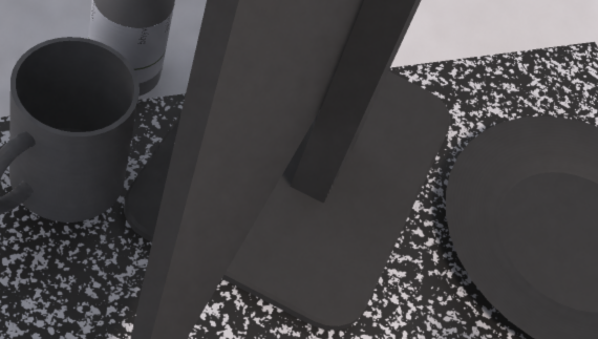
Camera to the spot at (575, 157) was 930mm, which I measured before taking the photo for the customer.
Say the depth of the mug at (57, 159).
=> About 724mm.
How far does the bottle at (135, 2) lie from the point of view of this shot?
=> About 786mm.
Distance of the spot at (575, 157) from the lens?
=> 930mm.
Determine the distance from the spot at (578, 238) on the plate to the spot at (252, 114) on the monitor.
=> About 512mm.
